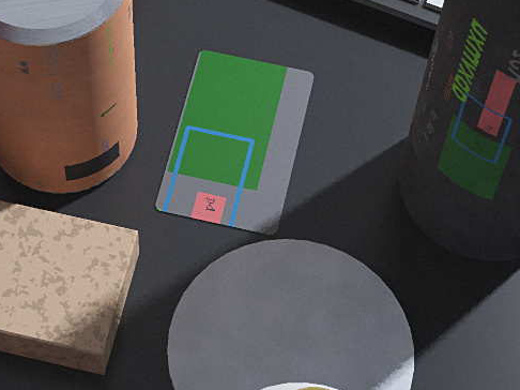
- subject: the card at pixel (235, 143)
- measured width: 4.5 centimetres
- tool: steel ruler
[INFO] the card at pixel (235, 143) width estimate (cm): 4.5
